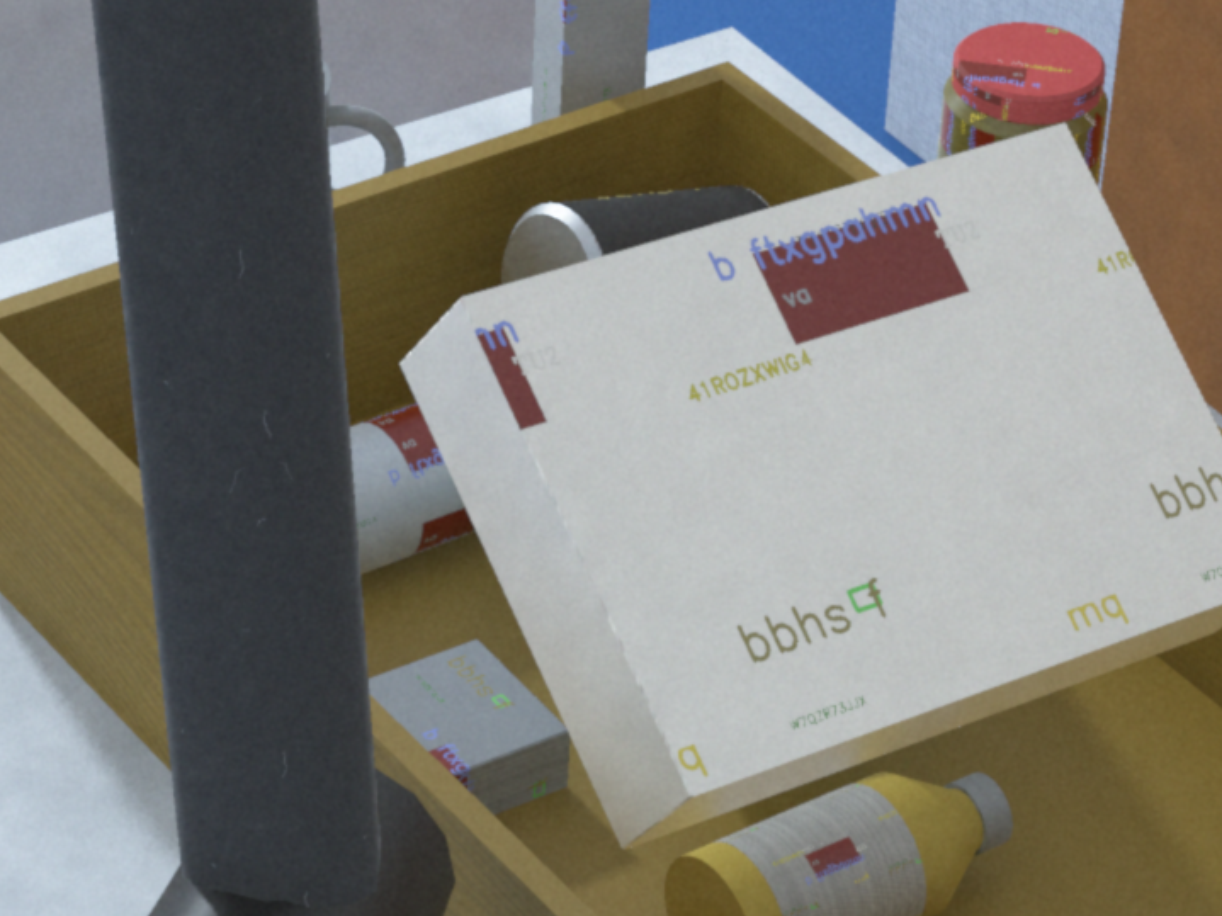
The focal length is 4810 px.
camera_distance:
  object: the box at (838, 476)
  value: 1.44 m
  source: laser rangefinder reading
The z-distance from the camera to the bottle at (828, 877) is 1.45 m.
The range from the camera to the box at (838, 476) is 1.44 m.
